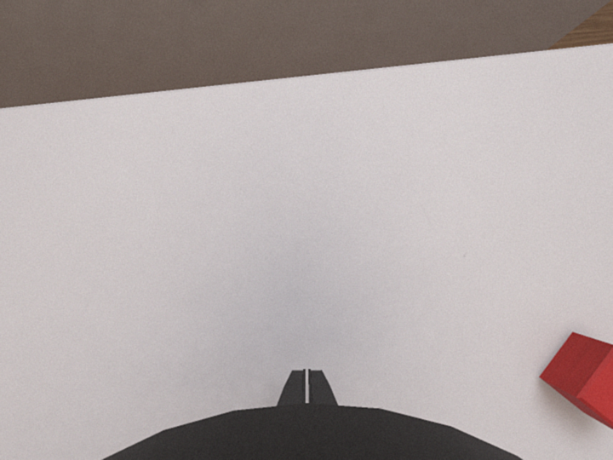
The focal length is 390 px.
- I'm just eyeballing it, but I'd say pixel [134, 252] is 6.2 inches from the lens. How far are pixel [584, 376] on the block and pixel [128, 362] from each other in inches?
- ~8 inches
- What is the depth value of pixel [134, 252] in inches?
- ~7.3 inches
